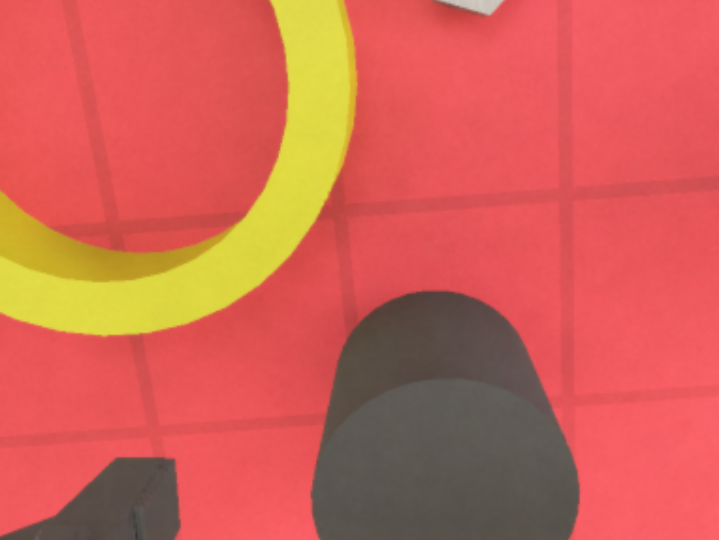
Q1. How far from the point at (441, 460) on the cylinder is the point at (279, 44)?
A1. 3.6 in

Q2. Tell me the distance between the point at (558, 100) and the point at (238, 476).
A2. 4.6 in

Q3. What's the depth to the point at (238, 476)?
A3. 7.6 in

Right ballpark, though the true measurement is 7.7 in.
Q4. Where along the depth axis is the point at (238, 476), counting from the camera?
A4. 7.7 in

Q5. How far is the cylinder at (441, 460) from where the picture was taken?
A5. 5.2 in

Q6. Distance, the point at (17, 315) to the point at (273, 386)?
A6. 2.3 in

